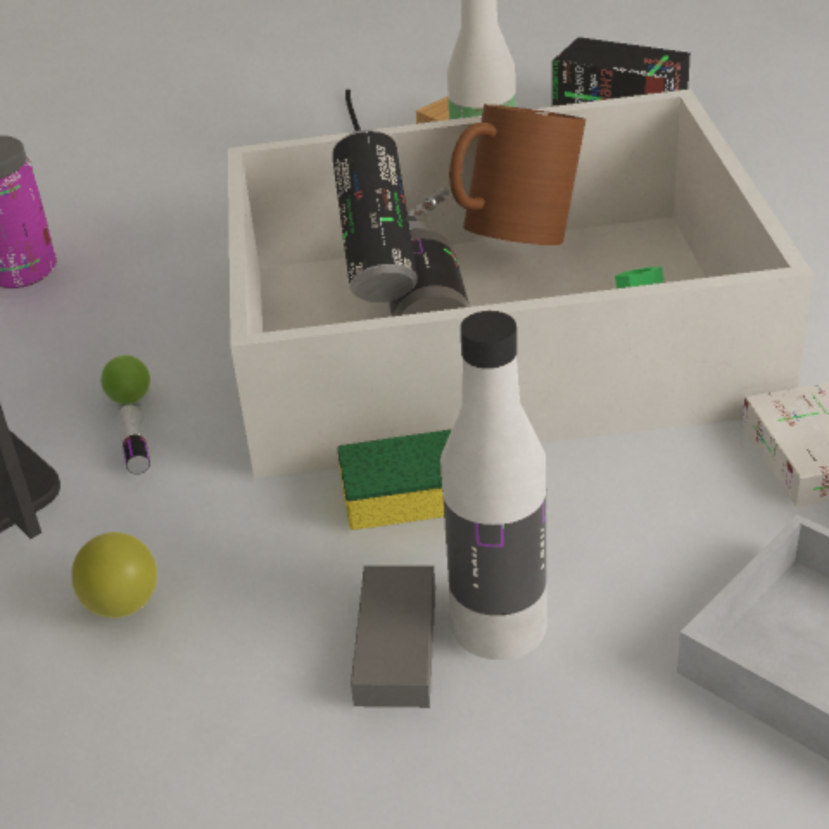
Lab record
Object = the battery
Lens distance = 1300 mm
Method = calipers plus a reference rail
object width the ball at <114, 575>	70 mm.
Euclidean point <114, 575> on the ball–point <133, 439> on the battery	228 mm.
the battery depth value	1300 mm.
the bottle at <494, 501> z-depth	958 mm.
